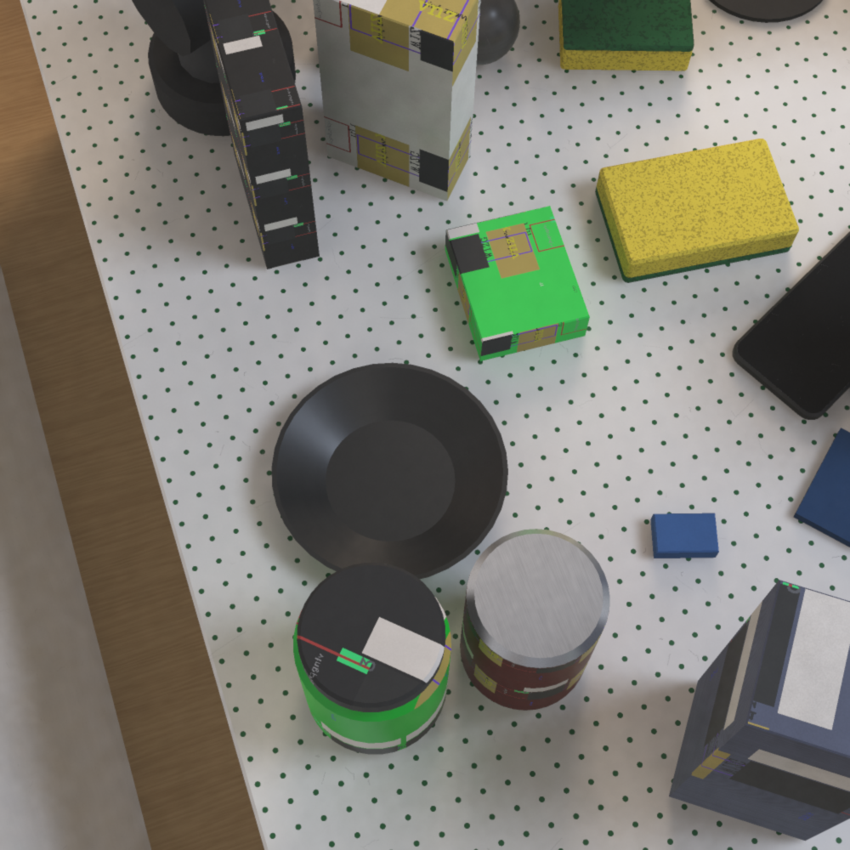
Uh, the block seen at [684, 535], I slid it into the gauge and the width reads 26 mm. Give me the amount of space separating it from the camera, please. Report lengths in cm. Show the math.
Physical span = 2.6 cm, as given
Opposite edges: (684, 513), (684, 558)
Span in the image = 558 - 513 = 45 px
Focal length ~ 1430 px
Distance from the camera = focal length * physical span / span in the image = 1430 * 2.6 / 45 = 82.6 cm
